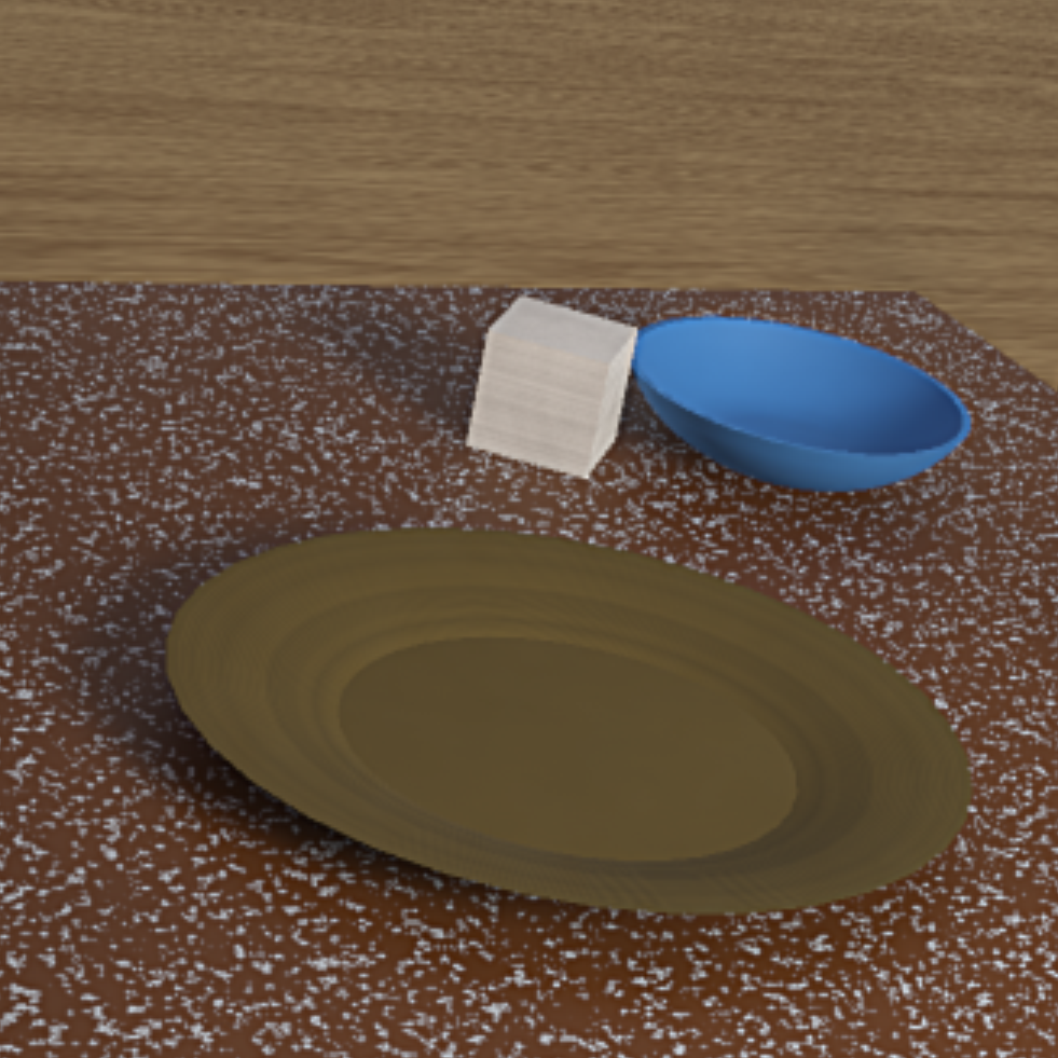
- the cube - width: 5 cm
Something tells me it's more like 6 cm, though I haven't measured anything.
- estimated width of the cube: 5 cm
